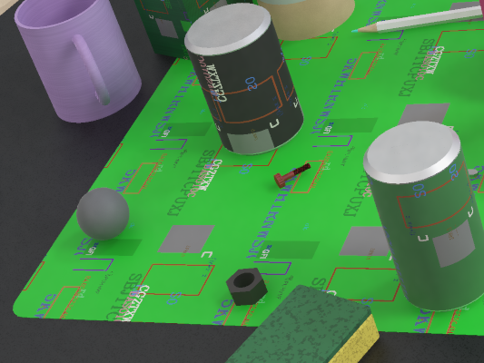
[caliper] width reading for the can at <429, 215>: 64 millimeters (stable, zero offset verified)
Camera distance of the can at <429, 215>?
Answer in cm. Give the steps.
Actual span ≈ 6.4 cm (from the question)
Edge pixels: (384, 230), (476, 202)
Span in pixels = √((476 − 384)² + (230 − 202)²) = 96 px
Focal length ≈ 1480 px
Distance from the camera = focal length × actual span / span in pixels = 1480 × 6.4 / 96 = 98.7 cm
